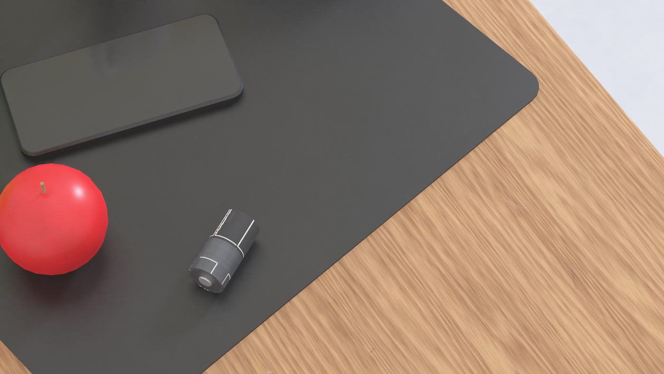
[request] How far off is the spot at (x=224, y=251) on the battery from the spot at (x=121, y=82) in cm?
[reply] Roughly 16.6 cm.
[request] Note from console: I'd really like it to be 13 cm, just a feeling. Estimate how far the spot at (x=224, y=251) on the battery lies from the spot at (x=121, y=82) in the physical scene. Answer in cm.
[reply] Roughly 16.6 cm.
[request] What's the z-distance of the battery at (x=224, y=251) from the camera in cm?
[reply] Roughly 117.3 cm.
